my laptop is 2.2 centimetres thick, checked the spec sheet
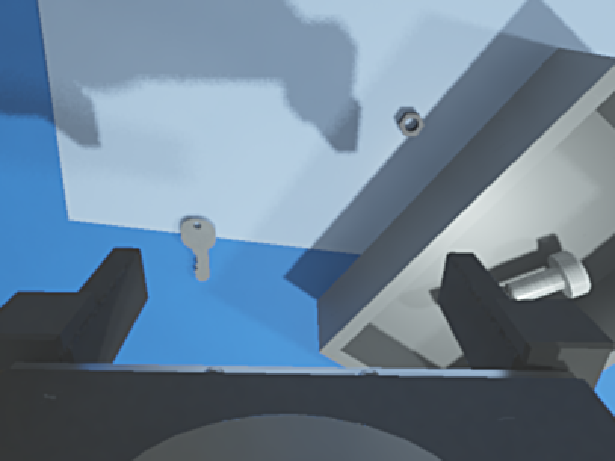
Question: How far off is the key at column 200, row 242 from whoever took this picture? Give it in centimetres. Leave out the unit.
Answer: 22.7

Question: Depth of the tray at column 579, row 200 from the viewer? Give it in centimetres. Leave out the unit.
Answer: 21.8

